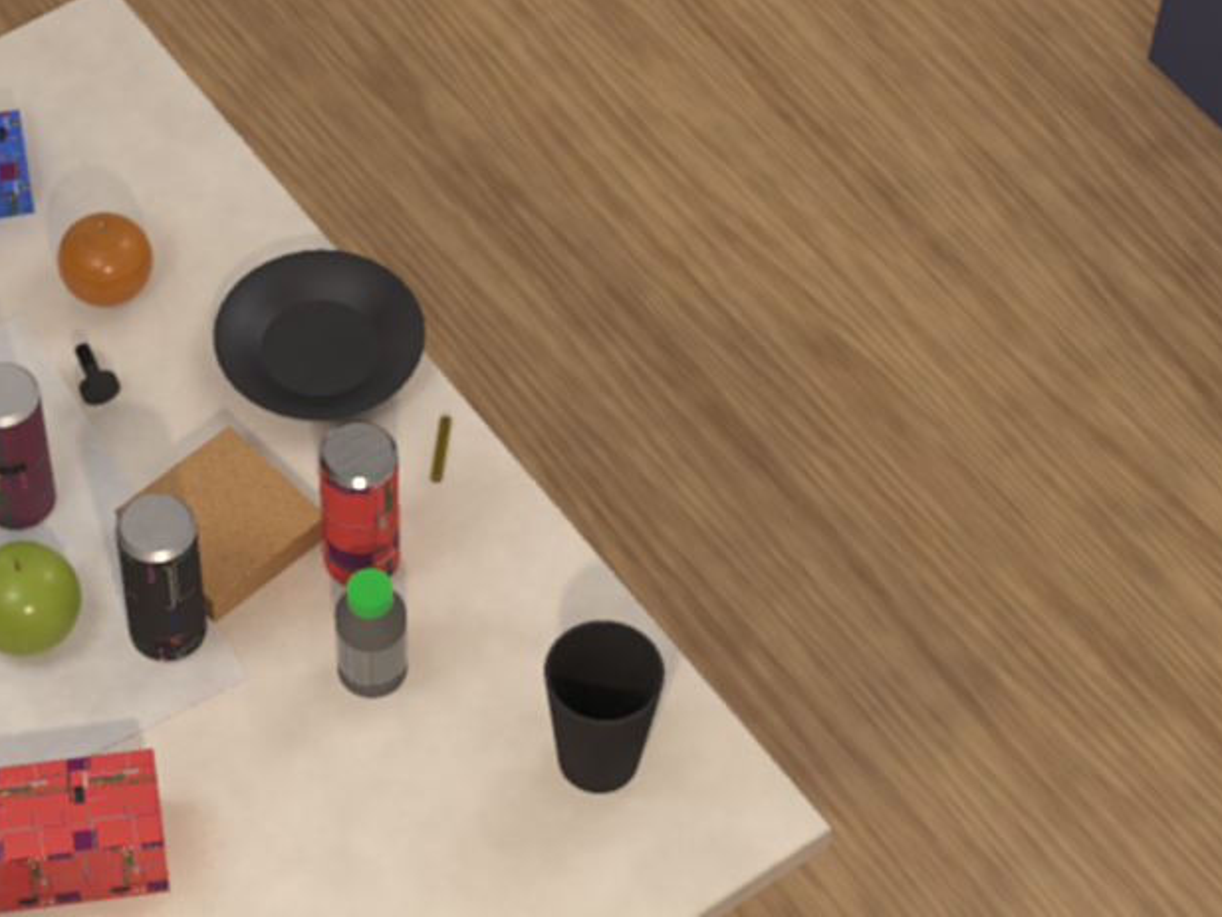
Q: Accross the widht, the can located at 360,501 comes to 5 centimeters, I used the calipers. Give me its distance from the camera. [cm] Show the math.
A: Physical size: about 5.0 cm, as given
Edge pixels: (323, 504), (398, 502)
Size in pixels = sqrt((398 - 323)^2 + (504 - 502)^2) = 75 px
Focal length: about 3590 px
Depth = focal length * physical size / size in pixels = 3590 * 5.0 / 75 = 239.3 cm
